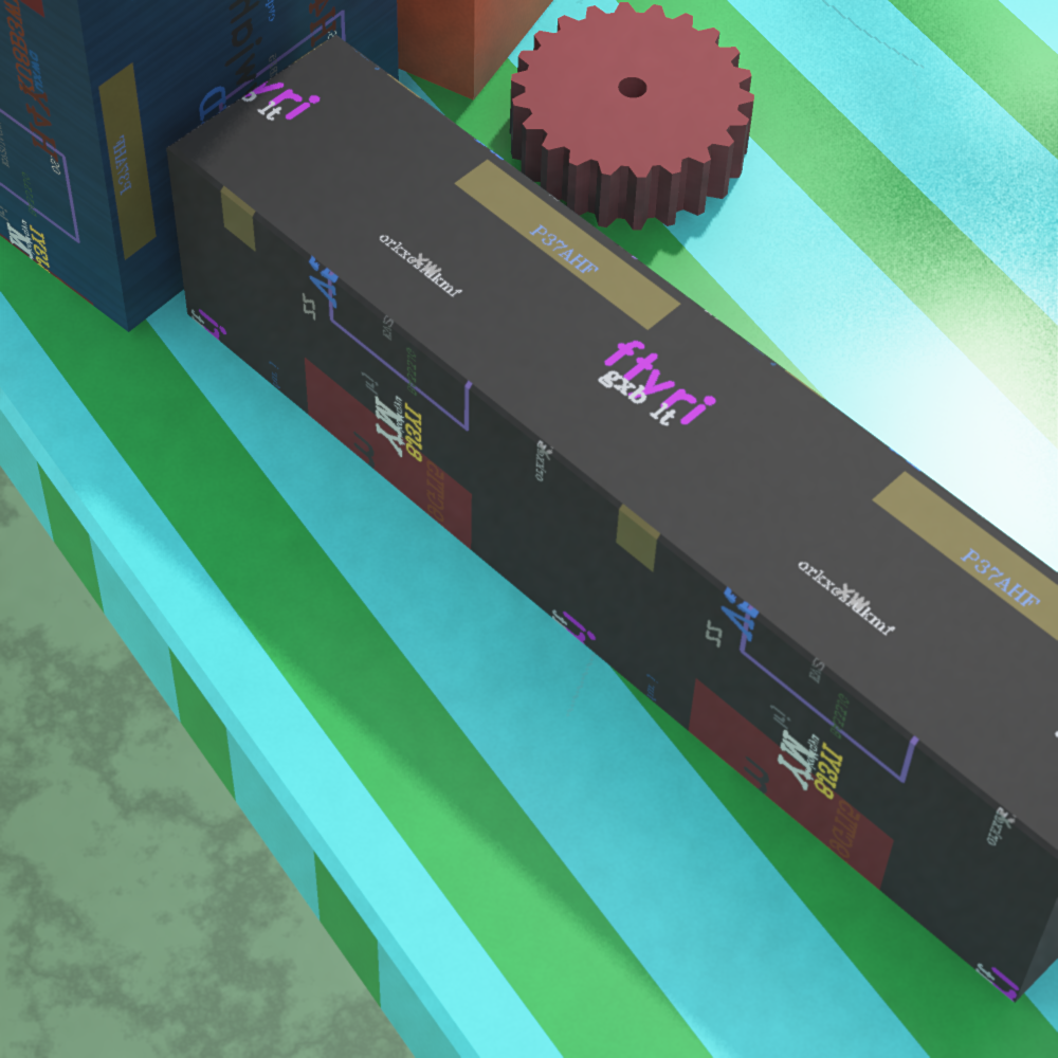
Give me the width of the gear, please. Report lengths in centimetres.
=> about 4.7 cm
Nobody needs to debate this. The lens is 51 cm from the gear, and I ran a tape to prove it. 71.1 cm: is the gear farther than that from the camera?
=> no
